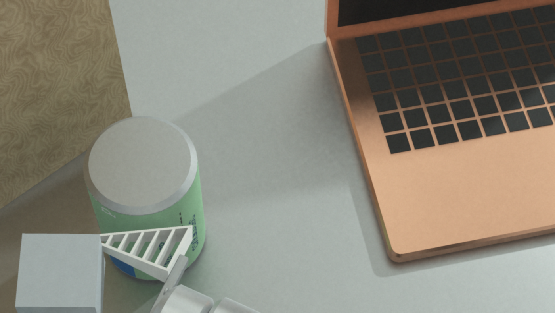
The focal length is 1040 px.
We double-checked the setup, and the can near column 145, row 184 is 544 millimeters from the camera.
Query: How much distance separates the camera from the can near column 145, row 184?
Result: 544 millimeters
